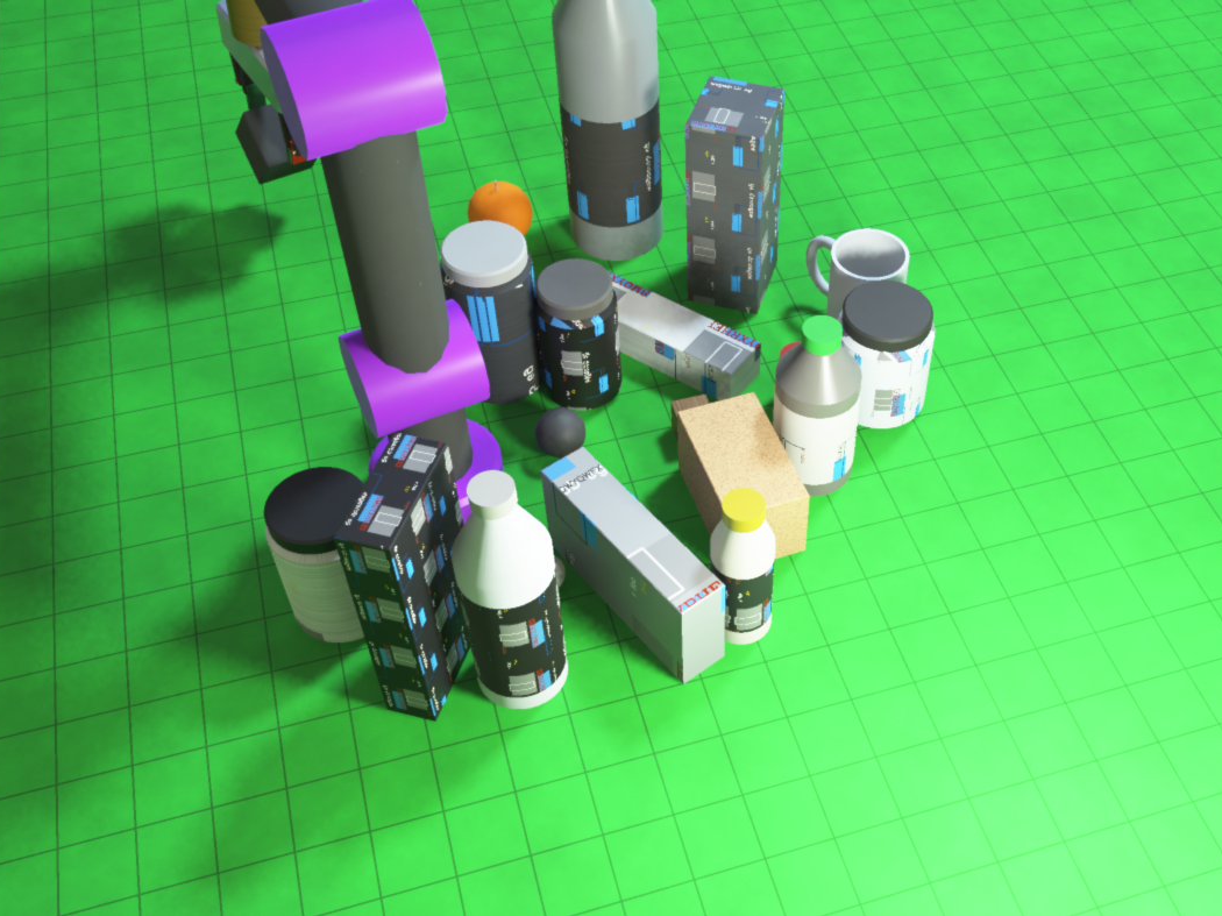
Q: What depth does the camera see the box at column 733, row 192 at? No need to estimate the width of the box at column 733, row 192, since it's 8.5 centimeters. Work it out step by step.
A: Physical size ≈ 8.5 cm (given)
Endpoints: (686, 192), (779, 197)
Size in pixels = √((779 − 686)² + (197 − 192)²) = 93 px
Focal length ≈ 1460 px
Distance from the camera = focal length × physical size ÷ size in pixels = 1460 × 8.5 ÷ 93 = 133.4 cm
